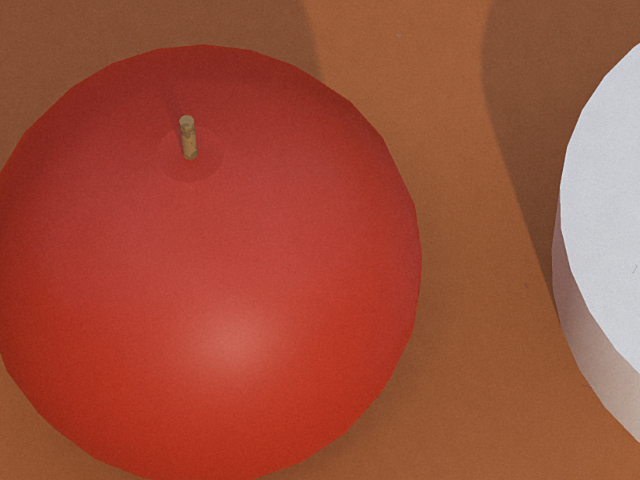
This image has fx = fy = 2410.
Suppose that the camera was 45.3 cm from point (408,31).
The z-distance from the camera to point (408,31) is 45.3 cm.
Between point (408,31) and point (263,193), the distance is 10.2 cm.
